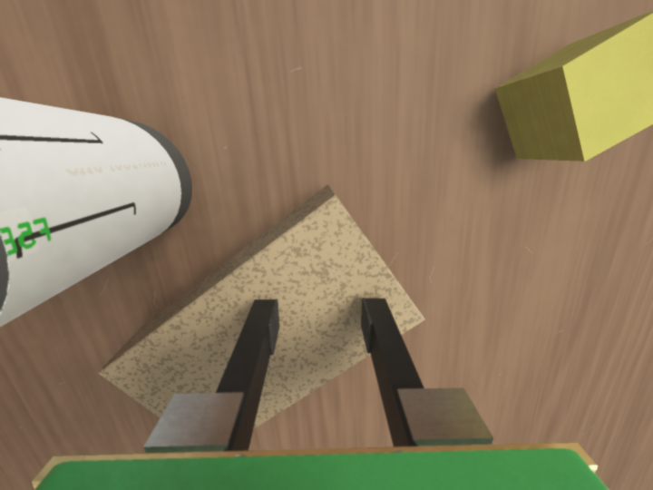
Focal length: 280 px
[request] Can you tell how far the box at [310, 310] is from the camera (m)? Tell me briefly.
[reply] Roughly 0.136 m from the viewpoint.
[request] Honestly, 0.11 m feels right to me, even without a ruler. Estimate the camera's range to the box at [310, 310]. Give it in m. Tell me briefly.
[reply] Maybe 0.136 m.
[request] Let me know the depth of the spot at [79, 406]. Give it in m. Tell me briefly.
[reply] Roughly 0.196 m from the viewpoint.
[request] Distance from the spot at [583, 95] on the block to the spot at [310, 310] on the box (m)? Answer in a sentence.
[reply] The distance is about 0.149 m.
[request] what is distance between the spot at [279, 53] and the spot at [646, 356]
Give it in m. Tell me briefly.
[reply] About 0.342 m.
